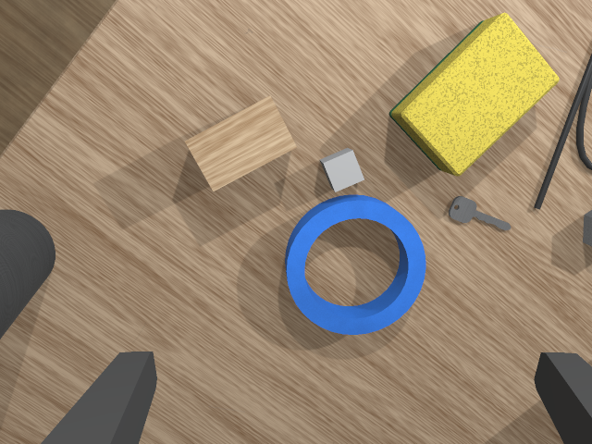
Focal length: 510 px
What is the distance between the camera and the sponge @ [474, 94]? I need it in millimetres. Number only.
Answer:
338
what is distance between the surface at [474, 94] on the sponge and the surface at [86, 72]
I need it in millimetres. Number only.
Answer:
263
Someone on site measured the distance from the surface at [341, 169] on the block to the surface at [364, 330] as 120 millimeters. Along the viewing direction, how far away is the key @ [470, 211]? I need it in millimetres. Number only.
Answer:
384
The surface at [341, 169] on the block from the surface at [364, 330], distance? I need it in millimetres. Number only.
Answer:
120
